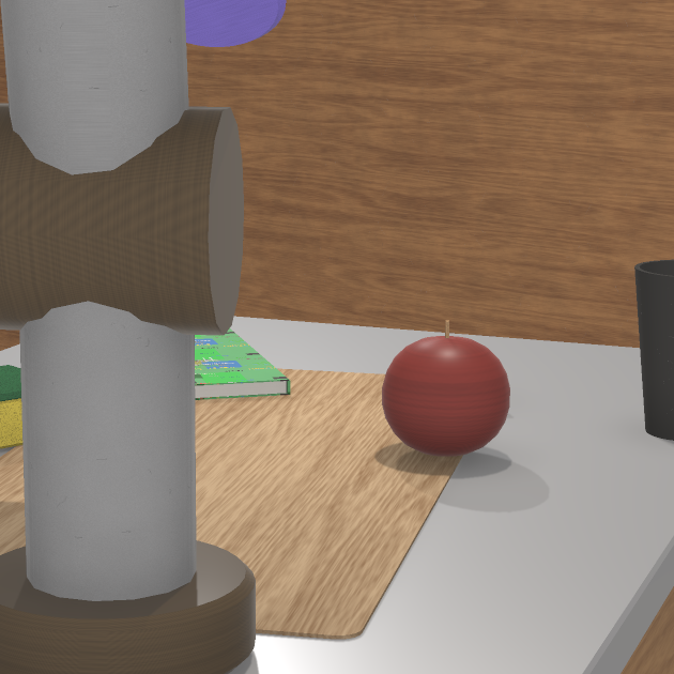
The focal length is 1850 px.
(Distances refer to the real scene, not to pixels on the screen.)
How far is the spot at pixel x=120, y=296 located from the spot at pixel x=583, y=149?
Approximately 3134 mm.

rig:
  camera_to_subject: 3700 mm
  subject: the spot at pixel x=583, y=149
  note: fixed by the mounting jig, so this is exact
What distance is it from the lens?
3700 mm.

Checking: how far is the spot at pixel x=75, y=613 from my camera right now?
Approximately 723 mm.

